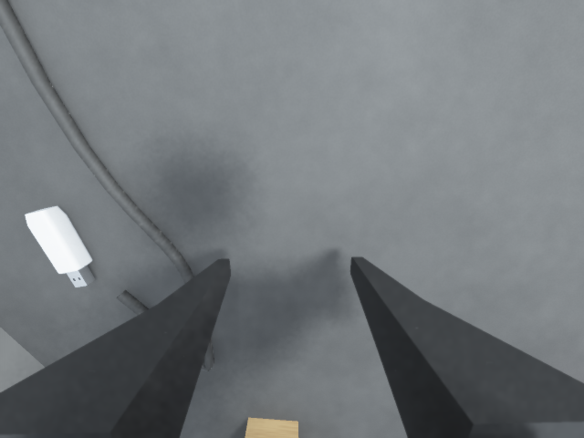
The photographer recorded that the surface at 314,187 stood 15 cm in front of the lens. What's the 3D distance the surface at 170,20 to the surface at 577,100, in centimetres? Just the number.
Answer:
22.3
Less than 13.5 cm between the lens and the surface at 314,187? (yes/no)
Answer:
No
